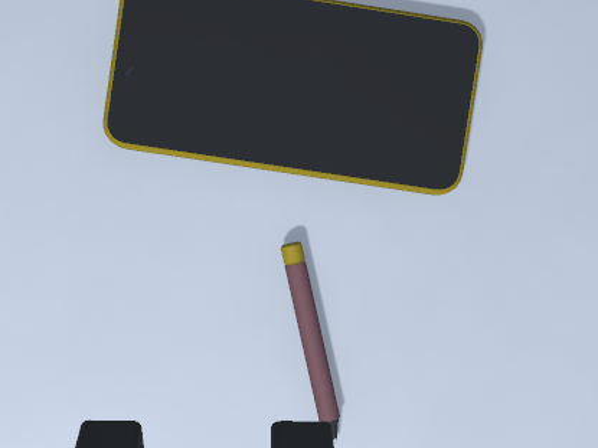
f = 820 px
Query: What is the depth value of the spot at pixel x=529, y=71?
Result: It's roughly 355 mm from the lens.
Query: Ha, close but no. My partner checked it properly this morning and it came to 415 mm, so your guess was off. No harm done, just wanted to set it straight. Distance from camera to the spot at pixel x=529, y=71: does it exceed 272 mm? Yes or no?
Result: yes
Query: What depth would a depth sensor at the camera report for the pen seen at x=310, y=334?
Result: 395 mm.
